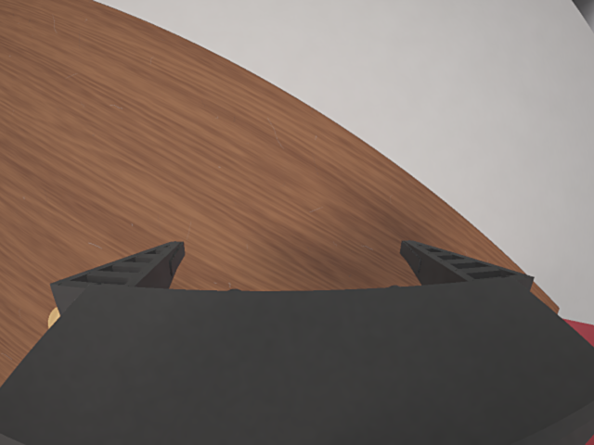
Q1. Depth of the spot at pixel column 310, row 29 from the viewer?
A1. 112.3 cm

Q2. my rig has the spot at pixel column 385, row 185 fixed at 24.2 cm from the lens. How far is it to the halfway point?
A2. 12.1 cm

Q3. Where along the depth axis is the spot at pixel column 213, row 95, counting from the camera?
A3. 20.5 cm

